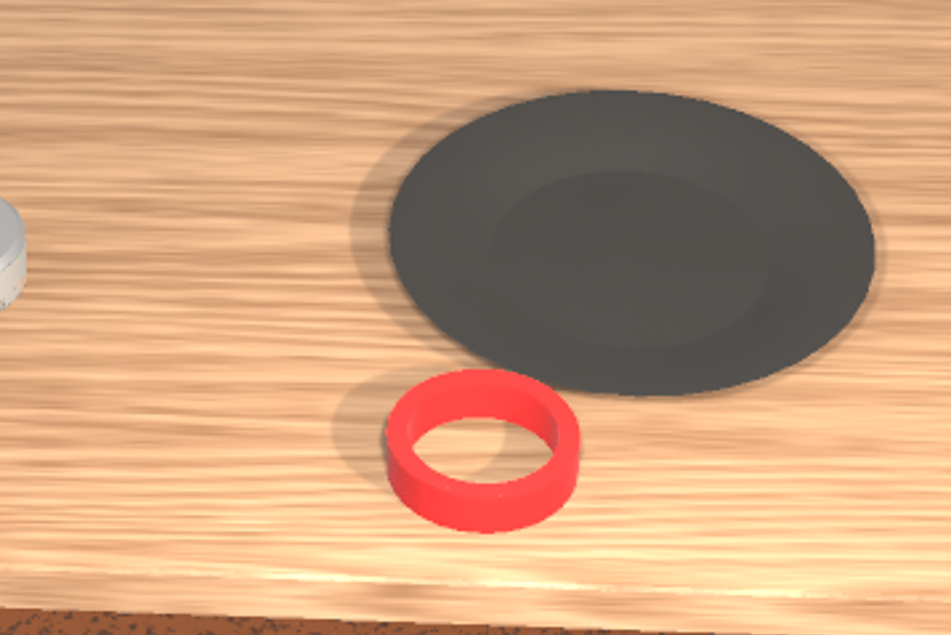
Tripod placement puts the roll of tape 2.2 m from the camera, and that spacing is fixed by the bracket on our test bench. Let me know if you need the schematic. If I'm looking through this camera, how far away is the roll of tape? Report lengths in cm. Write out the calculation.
Distance: about 220.0 cm (as stated)
Answer: 220.0 cm
